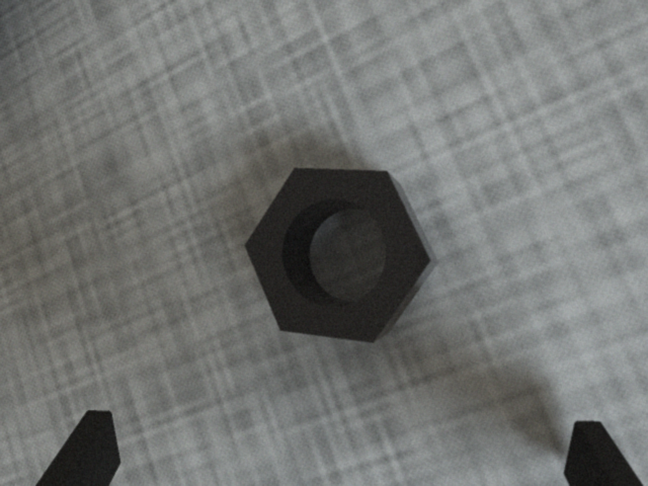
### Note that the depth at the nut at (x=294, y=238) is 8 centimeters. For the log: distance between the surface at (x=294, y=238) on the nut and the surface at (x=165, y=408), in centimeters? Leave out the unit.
4

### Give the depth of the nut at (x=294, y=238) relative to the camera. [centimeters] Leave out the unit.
8

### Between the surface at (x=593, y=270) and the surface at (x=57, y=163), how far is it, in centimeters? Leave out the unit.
10

